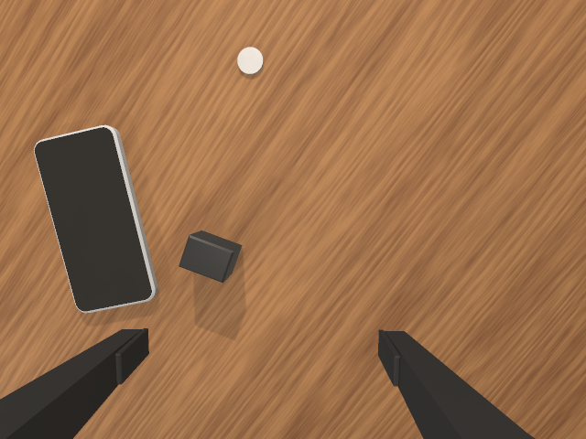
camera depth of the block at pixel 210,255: 21.9 cm.
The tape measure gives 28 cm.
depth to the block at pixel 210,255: 28 cm.
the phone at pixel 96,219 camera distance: 31 cm.
